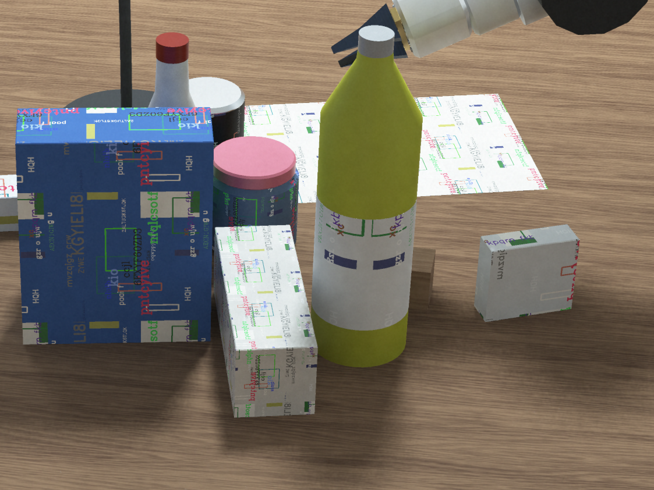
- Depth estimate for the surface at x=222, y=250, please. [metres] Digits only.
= 1.93
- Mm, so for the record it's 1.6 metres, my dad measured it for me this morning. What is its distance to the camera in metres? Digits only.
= 1.6
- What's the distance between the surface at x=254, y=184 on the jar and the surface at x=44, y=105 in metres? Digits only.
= 0.33
